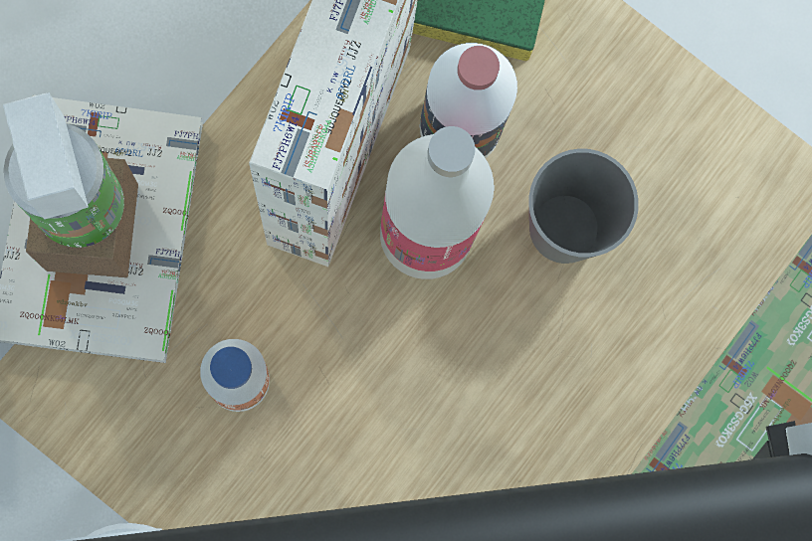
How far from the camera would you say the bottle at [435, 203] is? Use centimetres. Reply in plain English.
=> It's about 115.1cm away.
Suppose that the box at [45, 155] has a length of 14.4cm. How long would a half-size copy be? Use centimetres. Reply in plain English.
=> That comes to 7.2cm.
